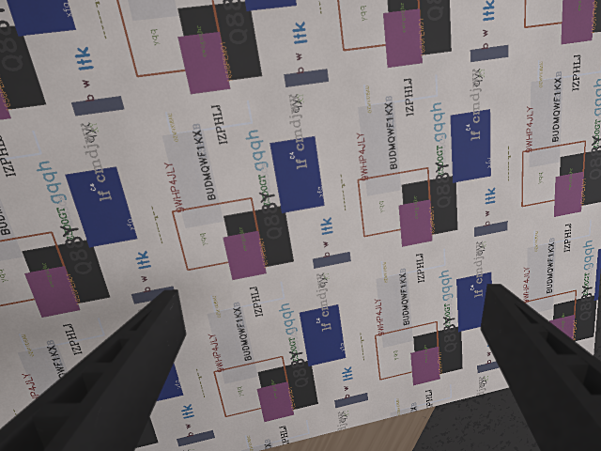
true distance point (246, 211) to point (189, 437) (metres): 0.112
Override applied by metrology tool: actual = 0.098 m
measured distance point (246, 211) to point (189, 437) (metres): 0.098
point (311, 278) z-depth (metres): 0.157
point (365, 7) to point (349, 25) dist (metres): 0.008
